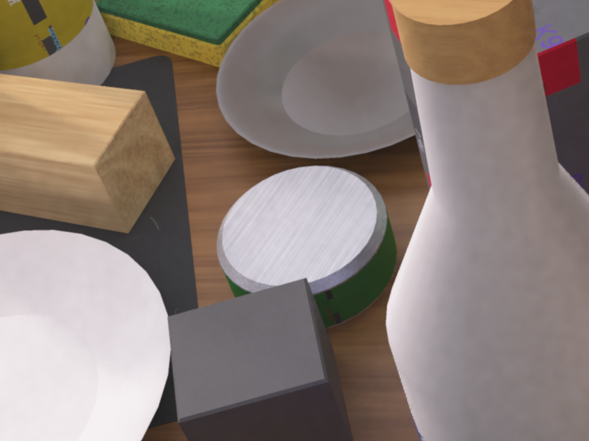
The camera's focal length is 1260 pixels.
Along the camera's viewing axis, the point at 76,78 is 76 cm out.
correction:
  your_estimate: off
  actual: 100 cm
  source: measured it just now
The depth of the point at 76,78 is 100 cm.
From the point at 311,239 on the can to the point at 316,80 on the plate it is 20 cm.
